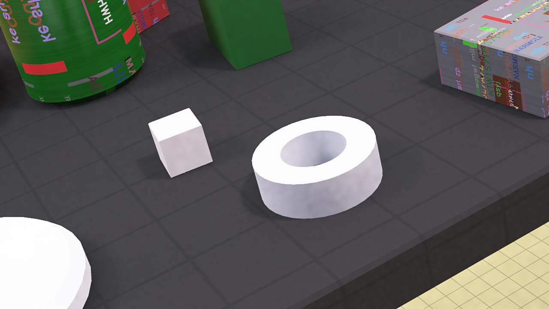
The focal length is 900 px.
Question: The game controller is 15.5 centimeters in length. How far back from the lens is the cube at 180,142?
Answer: 46 centimeters

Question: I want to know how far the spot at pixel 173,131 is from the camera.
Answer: 45.9 centimeters

